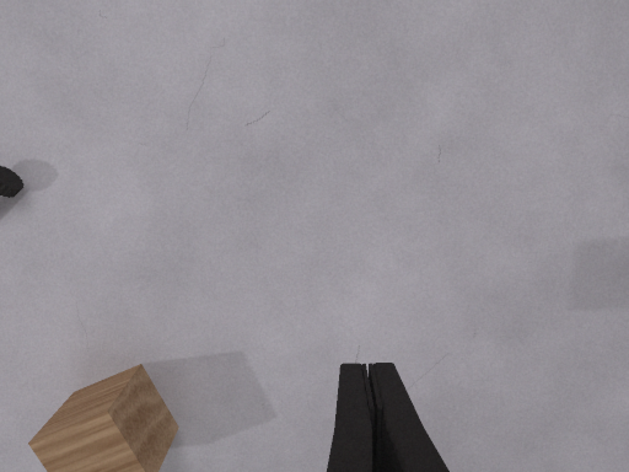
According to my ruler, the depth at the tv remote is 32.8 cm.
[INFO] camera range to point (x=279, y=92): 14.2 cm
